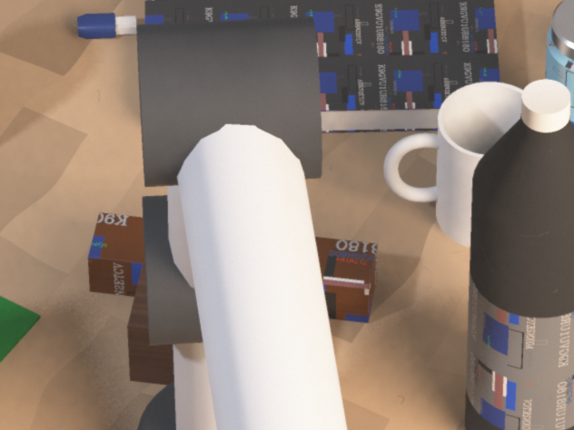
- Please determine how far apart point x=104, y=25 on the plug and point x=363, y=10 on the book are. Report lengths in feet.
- around 0.6 ft
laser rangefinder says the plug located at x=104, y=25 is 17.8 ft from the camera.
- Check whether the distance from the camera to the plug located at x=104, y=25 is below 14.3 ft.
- no
